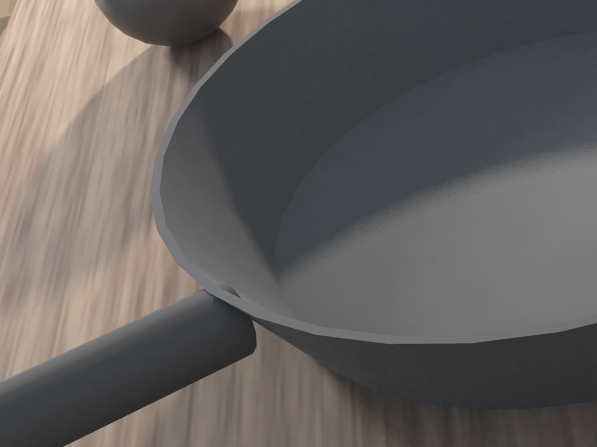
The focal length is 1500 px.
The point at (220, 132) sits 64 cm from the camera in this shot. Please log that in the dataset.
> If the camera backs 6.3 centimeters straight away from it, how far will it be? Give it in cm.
70.3 centimeters
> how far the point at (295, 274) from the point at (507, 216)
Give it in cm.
roughly 8.8 centimeters
